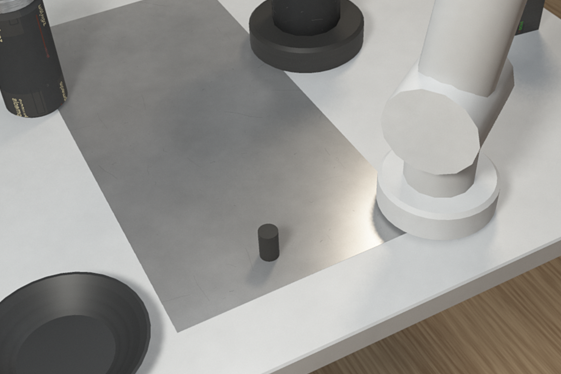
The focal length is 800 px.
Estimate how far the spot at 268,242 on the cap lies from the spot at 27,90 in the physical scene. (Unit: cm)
Roughly 34.2 centimetres.
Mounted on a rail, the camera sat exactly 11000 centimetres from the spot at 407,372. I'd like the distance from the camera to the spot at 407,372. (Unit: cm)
I think there's been a mix-up: it looks like 139.6 centimetres, not 11000 centimetres.
